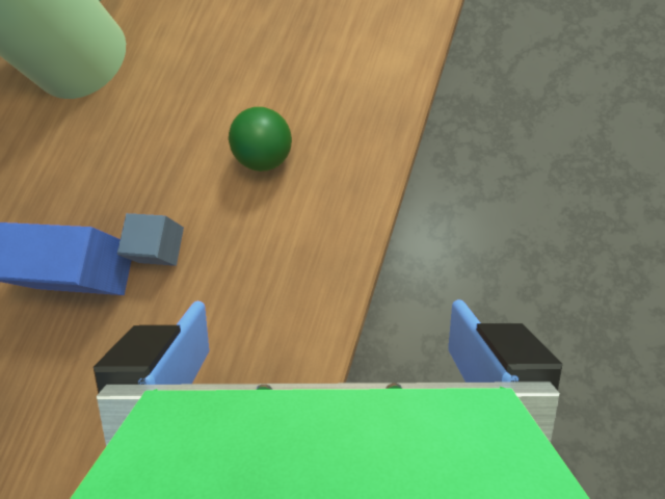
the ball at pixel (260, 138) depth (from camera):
26 cm
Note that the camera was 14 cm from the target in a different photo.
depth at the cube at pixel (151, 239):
26 cm
